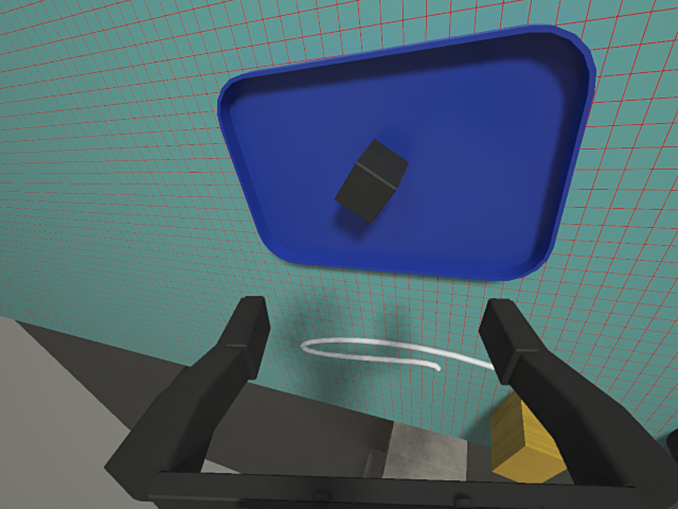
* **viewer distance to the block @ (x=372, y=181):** 21.8 cm
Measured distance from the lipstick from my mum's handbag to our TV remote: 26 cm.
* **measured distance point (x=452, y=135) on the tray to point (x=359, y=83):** 7.7 cm
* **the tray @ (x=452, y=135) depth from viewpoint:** 23.1 cm
